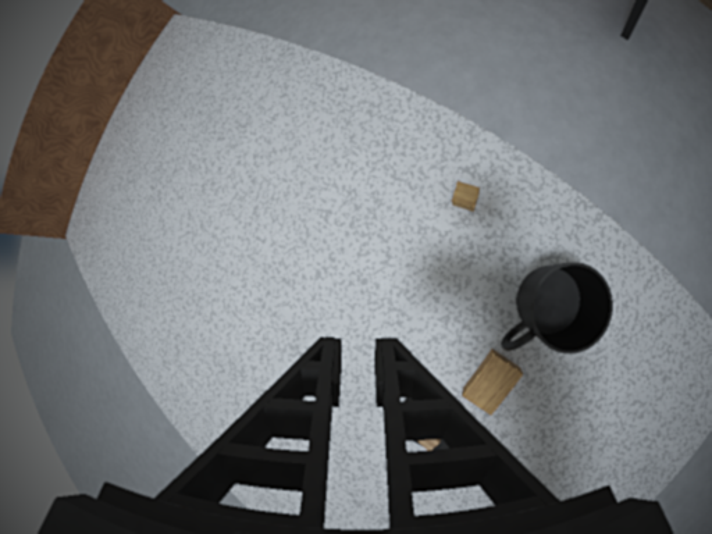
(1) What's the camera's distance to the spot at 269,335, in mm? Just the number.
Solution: 497
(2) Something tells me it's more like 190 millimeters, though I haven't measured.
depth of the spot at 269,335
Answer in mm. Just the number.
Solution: 497
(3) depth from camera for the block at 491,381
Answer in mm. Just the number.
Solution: 355
